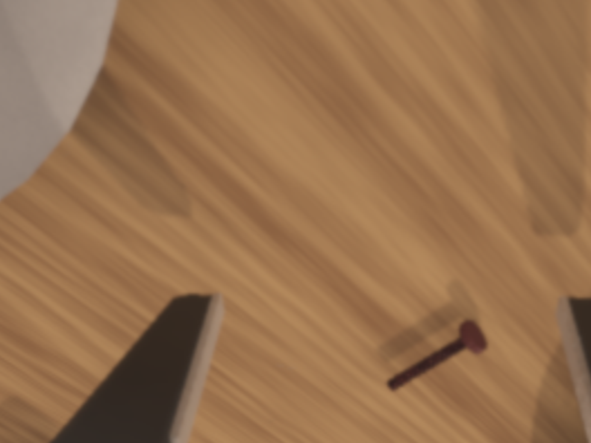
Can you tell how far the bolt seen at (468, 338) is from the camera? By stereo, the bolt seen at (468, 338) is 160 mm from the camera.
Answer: 160 mm
